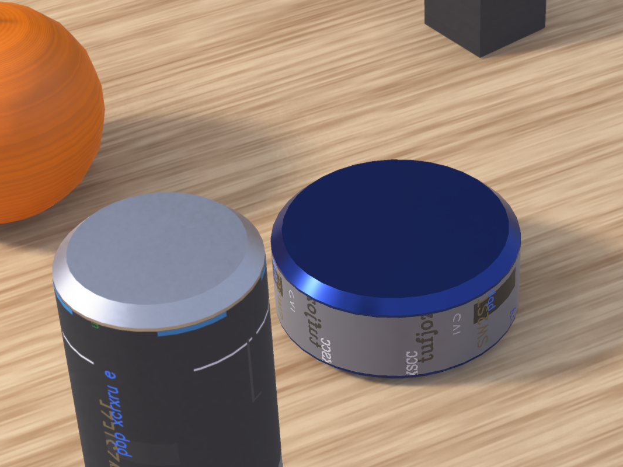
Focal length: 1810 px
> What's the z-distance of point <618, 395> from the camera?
~592 mm.
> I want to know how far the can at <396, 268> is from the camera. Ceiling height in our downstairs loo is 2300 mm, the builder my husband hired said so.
~594 mm.
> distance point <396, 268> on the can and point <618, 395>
~84 mm.
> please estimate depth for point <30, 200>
~653 mm.
